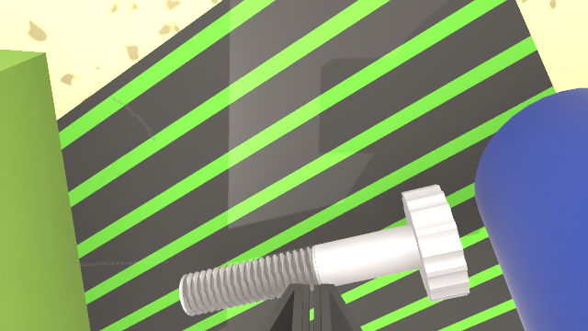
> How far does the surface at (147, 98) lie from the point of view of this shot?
Approx. 12.2 centimeters.
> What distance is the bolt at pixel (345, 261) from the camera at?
Approx. 11.9 centimeters.
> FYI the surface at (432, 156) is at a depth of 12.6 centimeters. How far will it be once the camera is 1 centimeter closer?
11.6 centimeters.
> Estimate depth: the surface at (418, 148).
Approx. 12.5 centimeters.
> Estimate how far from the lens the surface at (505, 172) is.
Approx. 10.8 centimeters.
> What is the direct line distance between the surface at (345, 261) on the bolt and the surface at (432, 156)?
Approx. 3.7 centimeters.
